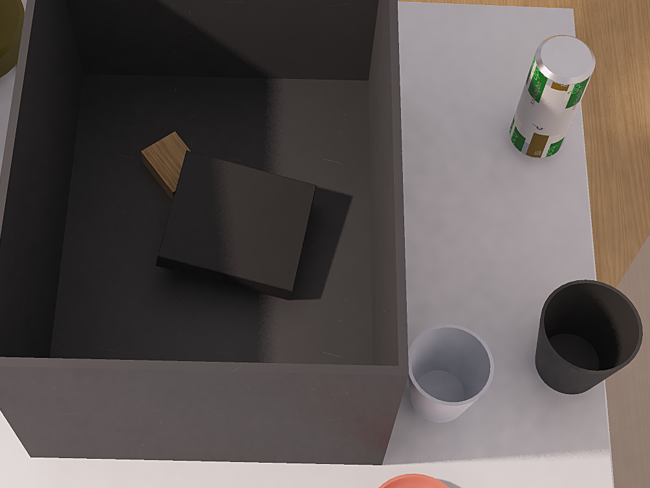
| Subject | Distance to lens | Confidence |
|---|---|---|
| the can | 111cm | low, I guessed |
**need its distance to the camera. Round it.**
104cm.

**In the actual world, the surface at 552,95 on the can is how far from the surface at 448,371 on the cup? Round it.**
26cm.

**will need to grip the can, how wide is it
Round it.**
5cm.

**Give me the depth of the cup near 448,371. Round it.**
103cm.

